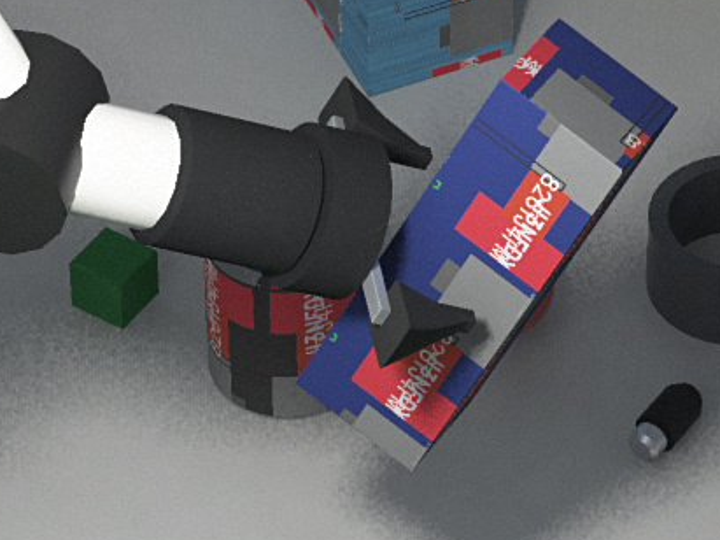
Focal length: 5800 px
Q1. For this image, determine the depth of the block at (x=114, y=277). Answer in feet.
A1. 10 ft.

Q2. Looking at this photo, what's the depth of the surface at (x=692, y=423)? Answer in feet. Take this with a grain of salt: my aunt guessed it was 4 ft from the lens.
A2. 10 ft.

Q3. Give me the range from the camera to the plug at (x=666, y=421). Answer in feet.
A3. 10 ft.

